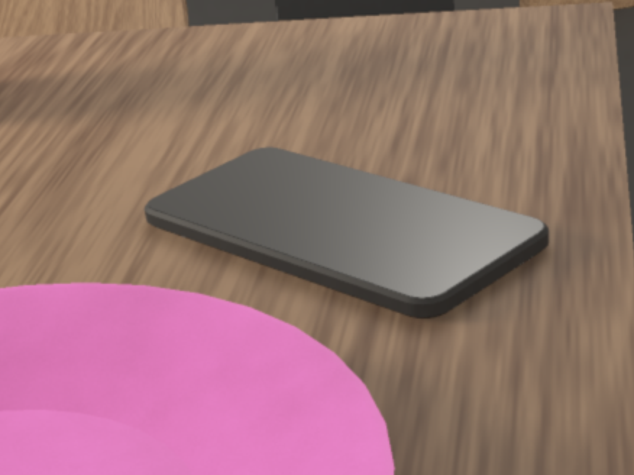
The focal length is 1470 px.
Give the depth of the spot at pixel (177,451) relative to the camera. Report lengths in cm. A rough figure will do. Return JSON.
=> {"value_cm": 45}
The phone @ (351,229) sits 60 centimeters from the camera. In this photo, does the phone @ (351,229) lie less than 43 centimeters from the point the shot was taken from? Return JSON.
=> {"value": false}
